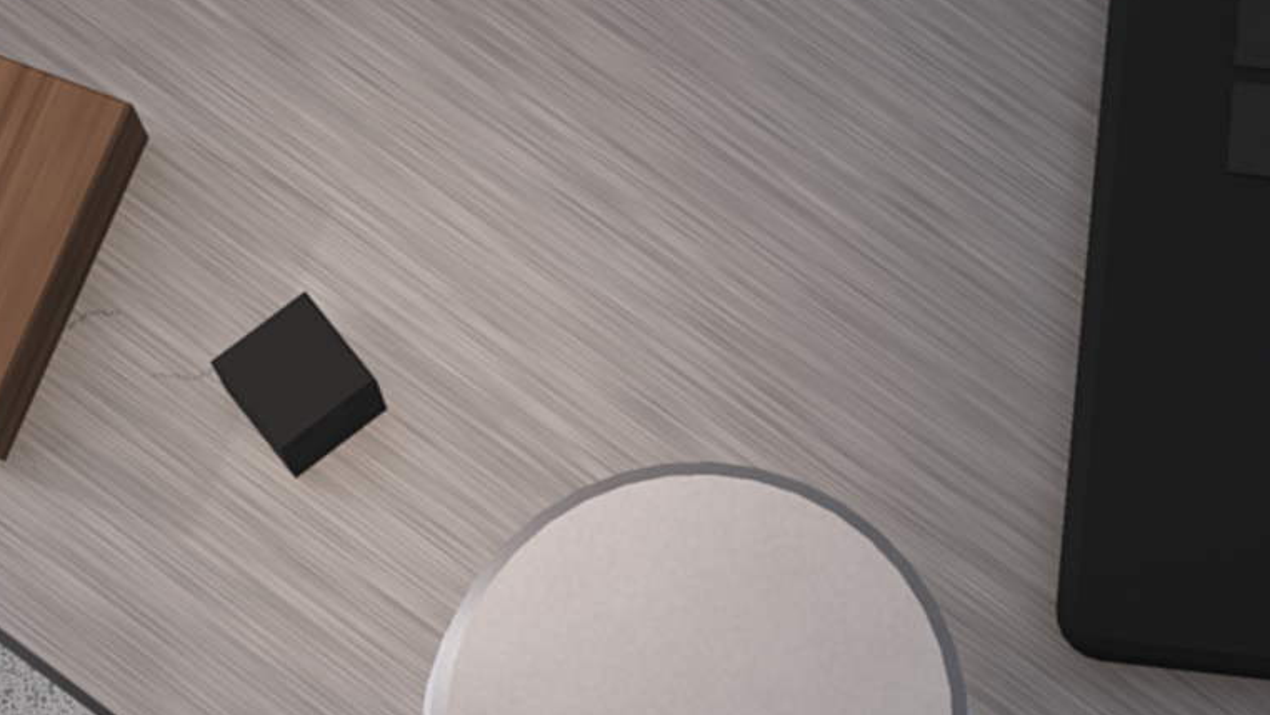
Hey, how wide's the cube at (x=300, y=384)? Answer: around 0.02 metres
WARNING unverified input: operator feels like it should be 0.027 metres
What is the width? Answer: around 0.02 metres
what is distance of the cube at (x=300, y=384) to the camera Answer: around 0.461 metres
